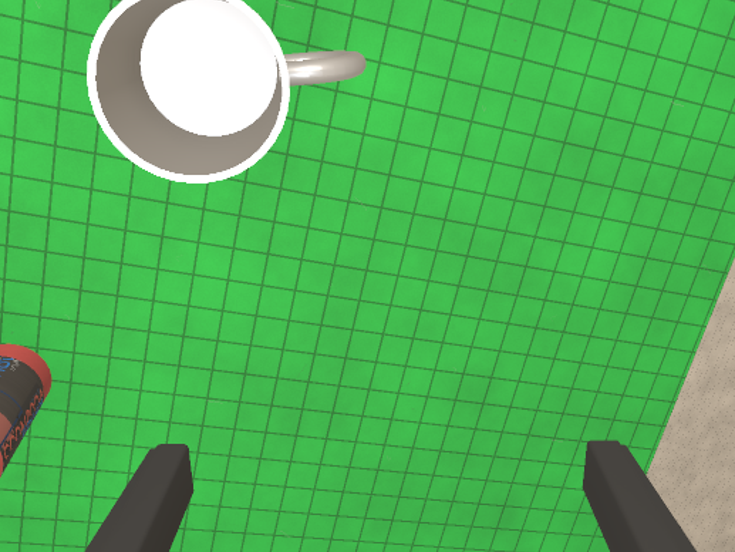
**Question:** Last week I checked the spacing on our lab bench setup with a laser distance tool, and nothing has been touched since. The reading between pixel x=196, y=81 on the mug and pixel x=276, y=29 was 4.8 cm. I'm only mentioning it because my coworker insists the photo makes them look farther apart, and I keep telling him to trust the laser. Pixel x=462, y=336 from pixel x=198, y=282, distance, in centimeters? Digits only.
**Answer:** 16.1

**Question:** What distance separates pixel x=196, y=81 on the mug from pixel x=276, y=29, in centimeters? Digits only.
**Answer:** 4.8

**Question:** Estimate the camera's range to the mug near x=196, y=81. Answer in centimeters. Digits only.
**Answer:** 33.9

